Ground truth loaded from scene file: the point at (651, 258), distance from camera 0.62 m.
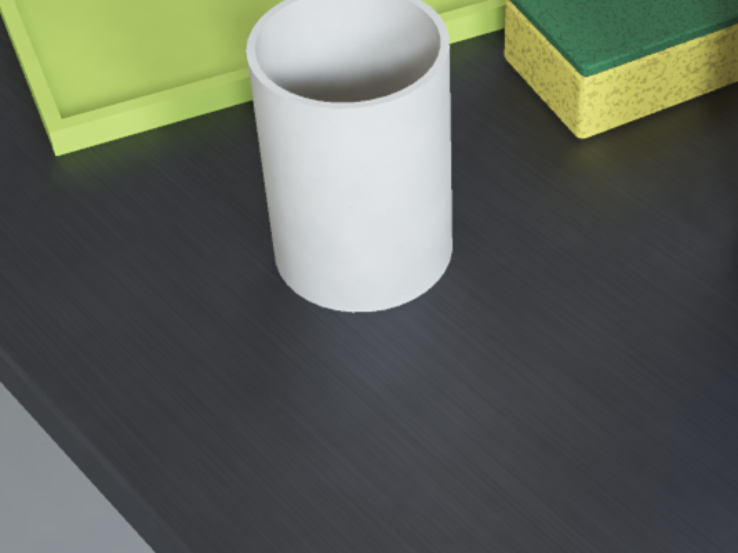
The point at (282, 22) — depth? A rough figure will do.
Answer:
Approximately 0.58 m.
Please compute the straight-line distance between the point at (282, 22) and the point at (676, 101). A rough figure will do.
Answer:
Approximately 0.21 m.
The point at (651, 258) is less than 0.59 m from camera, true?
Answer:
No.
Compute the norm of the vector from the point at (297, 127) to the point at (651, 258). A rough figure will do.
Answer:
Approximately 0.18 m.
